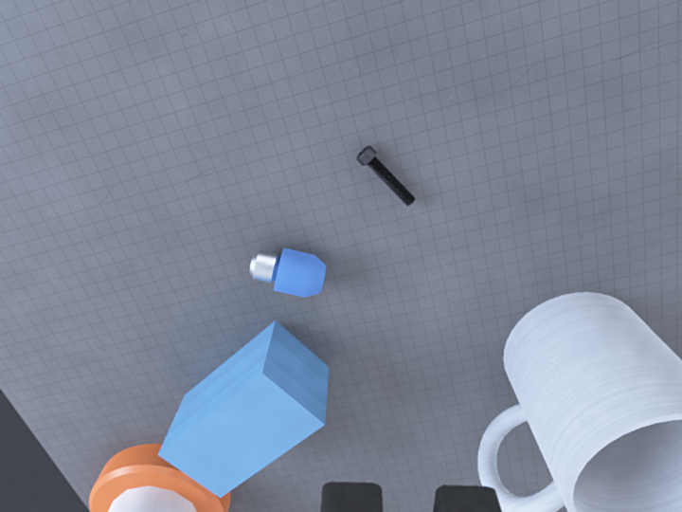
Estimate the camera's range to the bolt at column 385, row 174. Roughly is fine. 24 centimetres
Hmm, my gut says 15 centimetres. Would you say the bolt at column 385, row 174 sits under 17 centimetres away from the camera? no
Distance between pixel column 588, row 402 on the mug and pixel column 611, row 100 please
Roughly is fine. 14 centimetres
